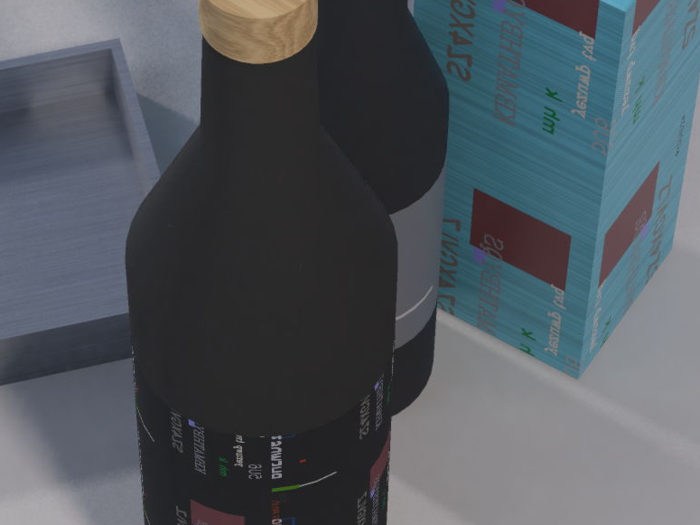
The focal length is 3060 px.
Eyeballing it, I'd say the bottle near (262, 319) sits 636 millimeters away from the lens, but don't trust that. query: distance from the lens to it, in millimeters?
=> 823
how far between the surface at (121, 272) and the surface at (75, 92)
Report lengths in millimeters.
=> 82
